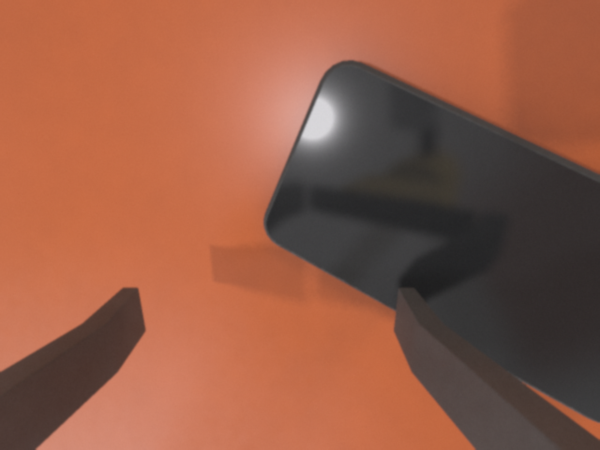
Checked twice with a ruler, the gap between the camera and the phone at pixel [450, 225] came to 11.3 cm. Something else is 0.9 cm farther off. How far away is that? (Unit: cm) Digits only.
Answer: 12.2
